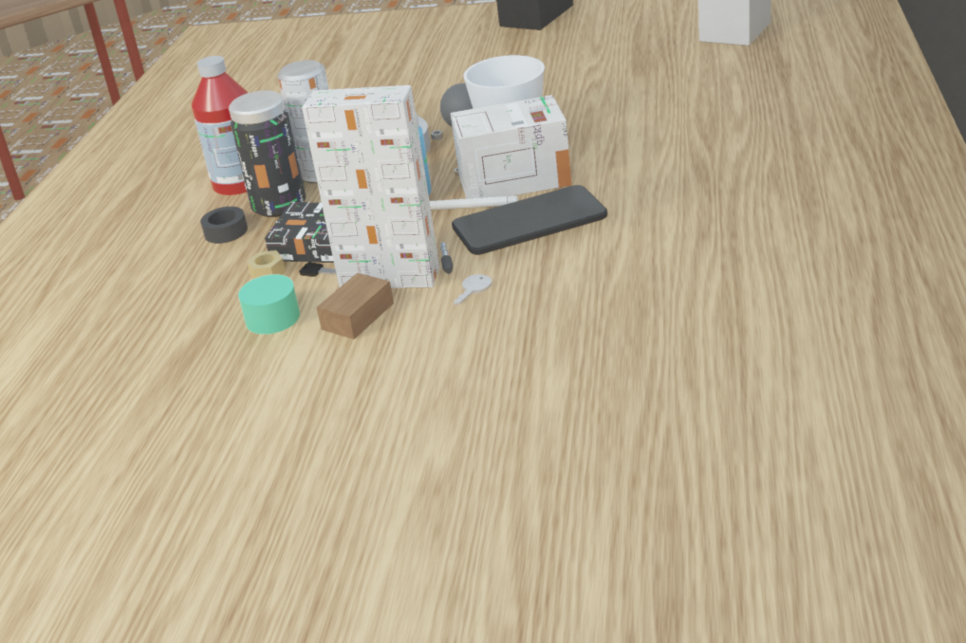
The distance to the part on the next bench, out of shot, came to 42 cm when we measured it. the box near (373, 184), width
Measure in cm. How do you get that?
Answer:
Distance from the camera ≈ 107.2 cm
Edges: (321, 196), (426, 180)
Apparent size = √((426 - 321)² + (196 - 180)²) = 106 px
Focal length ≈ 1170 px
Real size = distance from the camera × apparent size / focal length = 107.2 × 106 / 1170 = 9.7 cm
